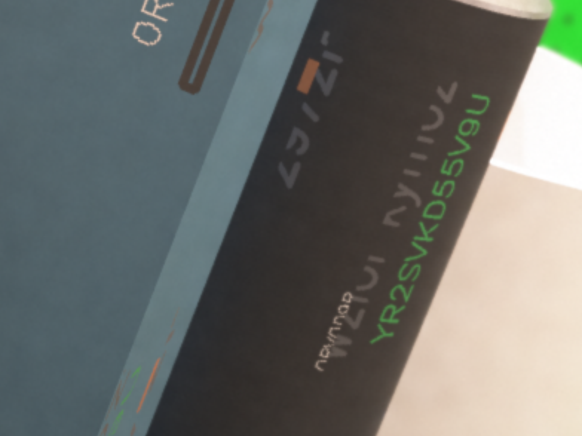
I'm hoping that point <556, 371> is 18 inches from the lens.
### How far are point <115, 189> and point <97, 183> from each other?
Approximately 0.1 inches.

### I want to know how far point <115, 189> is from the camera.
Approximately 14.2 inches.

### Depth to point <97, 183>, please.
Approximately 14.2 inches.

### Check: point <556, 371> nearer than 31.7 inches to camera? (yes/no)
Yes.

